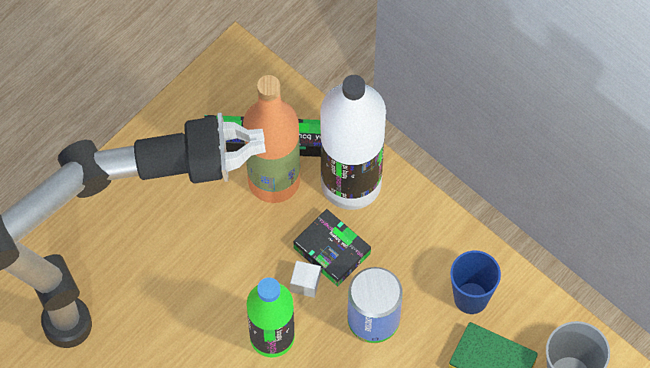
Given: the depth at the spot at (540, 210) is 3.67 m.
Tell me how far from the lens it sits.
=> 3.67 m
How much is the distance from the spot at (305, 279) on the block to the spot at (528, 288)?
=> 0.32 m
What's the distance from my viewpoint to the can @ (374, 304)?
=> 2.74 m
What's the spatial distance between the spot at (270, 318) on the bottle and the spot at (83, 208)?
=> 0.38 m
